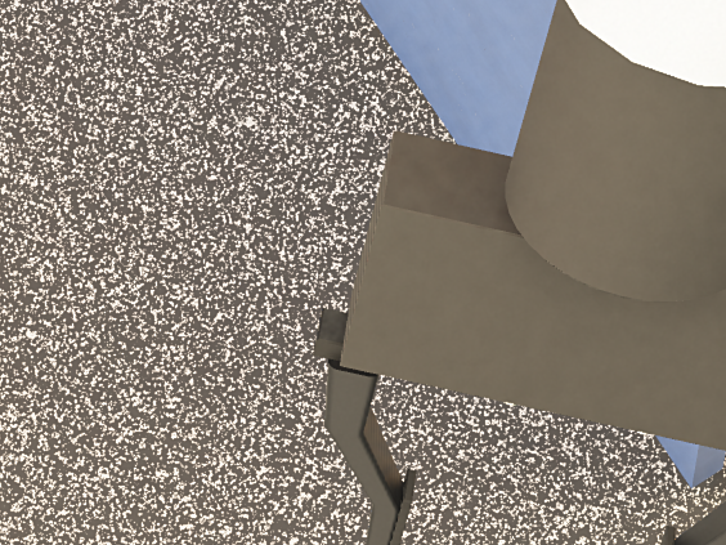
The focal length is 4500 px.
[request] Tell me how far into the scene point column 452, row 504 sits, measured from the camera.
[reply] 94.7 in
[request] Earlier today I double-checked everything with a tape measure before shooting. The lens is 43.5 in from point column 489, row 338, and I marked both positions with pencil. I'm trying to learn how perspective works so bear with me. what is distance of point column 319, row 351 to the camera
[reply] 44.3 in
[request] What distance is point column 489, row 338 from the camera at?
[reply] 43.5 in
